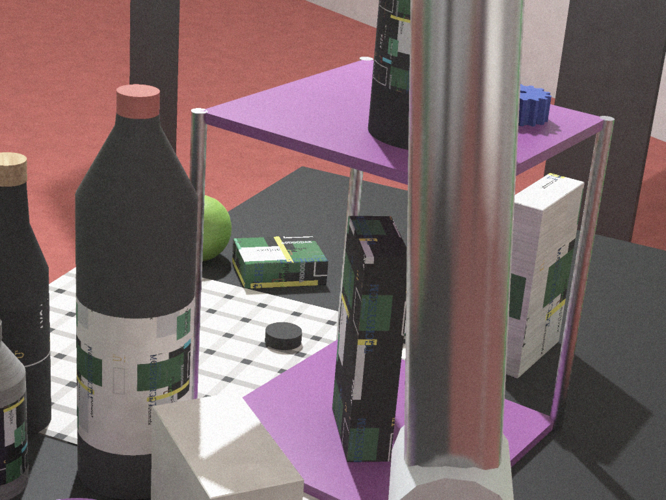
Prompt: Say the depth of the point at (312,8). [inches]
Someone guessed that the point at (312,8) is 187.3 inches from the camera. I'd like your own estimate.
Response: 225.4 inches.

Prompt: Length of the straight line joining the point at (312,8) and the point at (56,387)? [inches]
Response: 188.3 inches.

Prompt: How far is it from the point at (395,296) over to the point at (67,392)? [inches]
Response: 12.8 inches.

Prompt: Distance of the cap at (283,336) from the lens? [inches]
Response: 47.1 inches.

